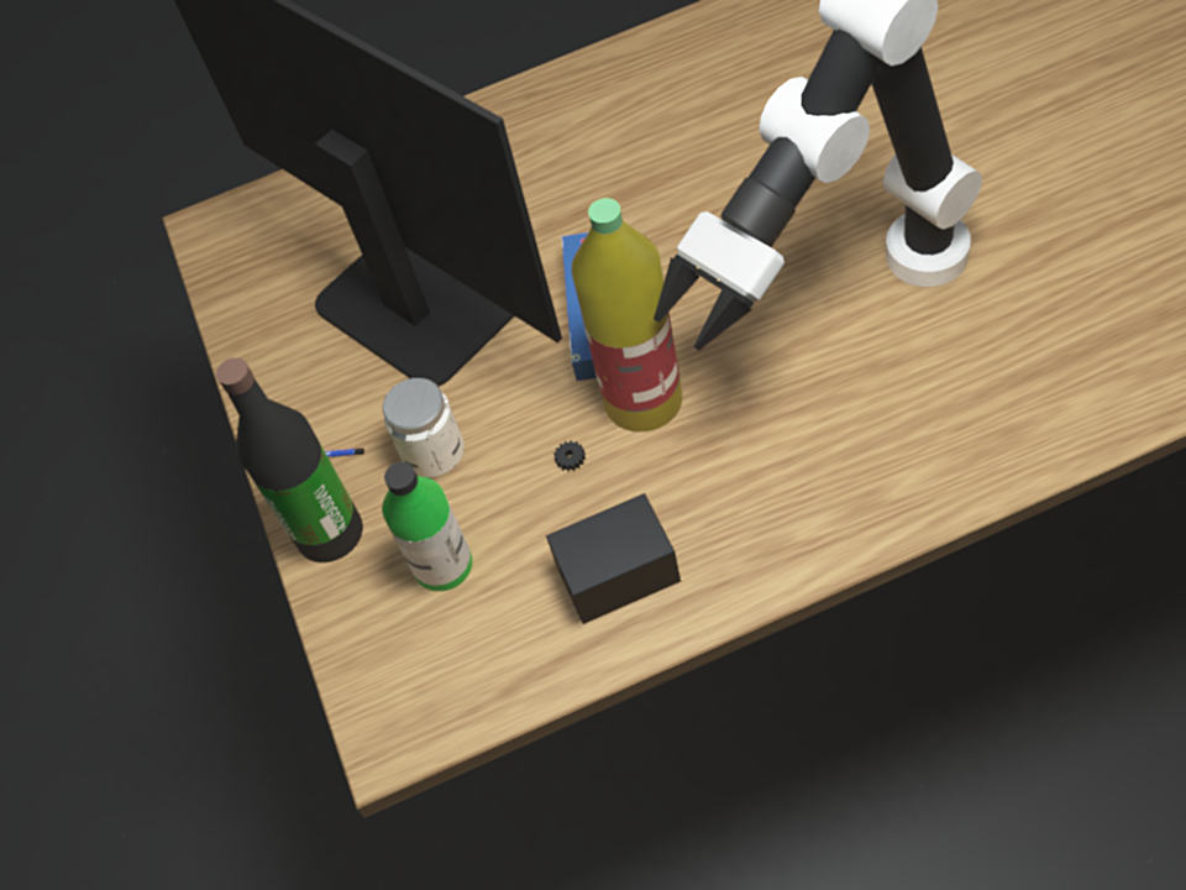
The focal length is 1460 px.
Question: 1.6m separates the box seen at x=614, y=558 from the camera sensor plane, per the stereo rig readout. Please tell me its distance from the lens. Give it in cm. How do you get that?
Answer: Depth: about 160.0 cm (given)
There's nothing to calculate: the depth is 160.0 cm.
